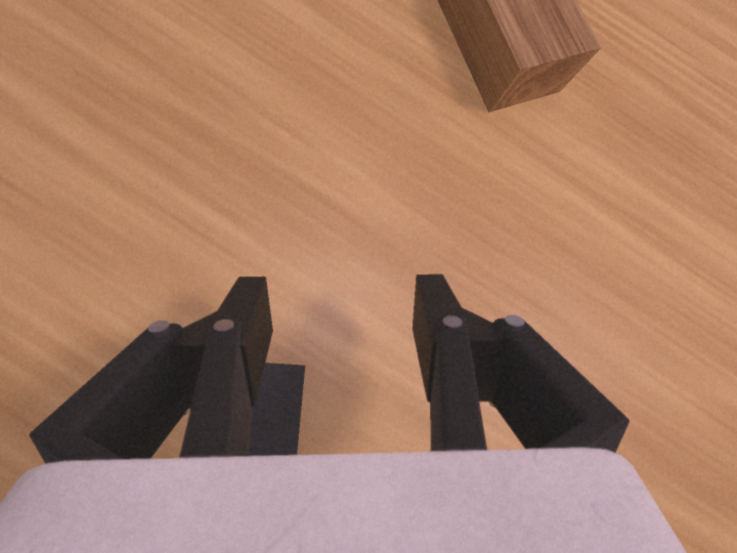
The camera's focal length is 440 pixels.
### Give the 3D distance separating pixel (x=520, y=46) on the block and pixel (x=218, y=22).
Approx. 12.7 cm

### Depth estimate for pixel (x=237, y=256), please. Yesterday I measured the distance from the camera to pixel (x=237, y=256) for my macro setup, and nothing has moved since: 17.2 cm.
17.2 cm

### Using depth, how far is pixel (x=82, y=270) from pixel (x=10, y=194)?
Approx. 4 cm

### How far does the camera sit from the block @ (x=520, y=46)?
Approx. 17.6 cm

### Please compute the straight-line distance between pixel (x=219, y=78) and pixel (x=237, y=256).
Approx. 7.7 cm

